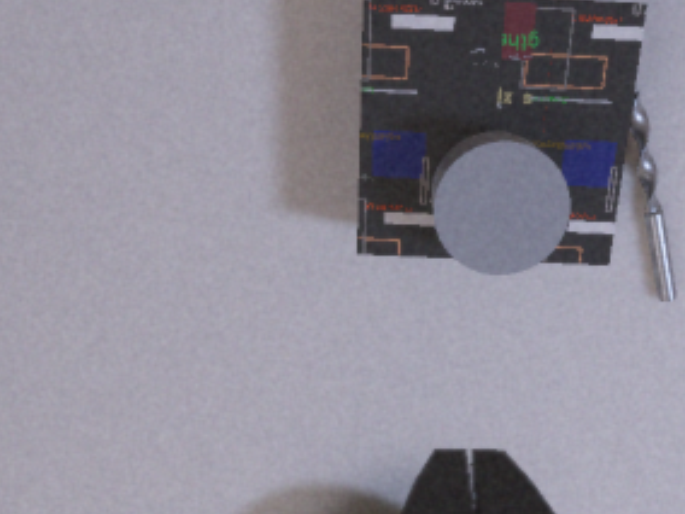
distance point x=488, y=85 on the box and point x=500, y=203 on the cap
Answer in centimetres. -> 5.4 centimeters
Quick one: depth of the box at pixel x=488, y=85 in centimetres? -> 30 centimeters
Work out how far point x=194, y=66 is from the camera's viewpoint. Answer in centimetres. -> 35.9 centimeters
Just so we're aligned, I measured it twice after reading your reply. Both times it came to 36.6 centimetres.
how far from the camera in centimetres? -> 36.6 centimeters
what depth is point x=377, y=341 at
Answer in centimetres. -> 40.1 centimeters
